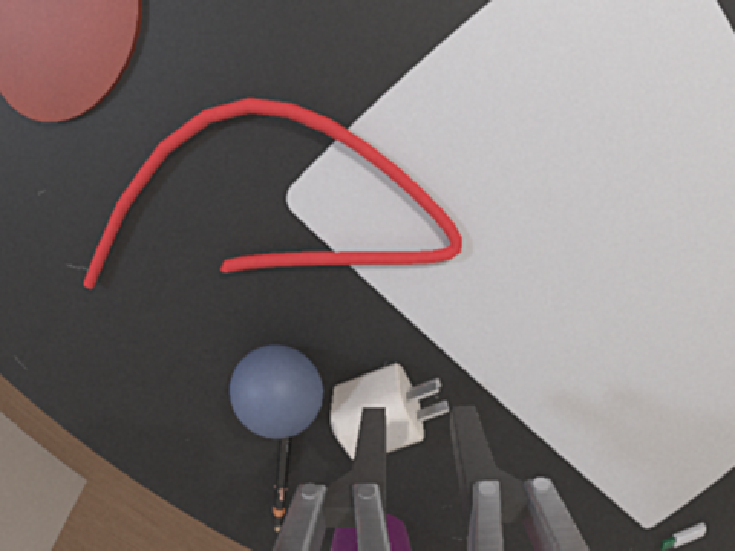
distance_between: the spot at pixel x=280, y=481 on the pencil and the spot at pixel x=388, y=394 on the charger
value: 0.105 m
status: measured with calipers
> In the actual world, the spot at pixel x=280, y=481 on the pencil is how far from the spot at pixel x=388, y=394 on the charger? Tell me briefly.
I get 0.105 m.
